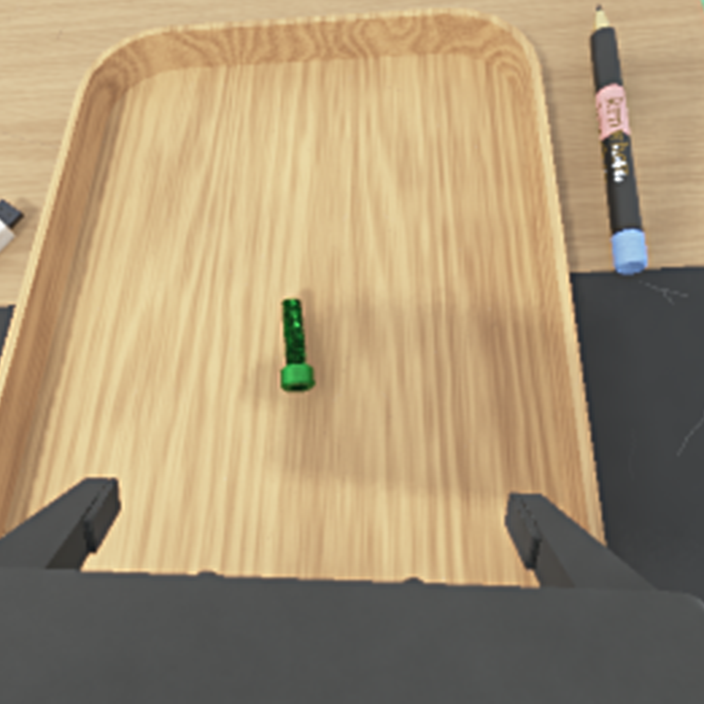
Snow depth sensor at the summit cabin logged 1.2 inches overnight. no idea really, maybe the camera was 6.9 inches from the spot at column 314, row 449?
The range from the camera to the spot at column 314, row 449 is 7.8 inches.
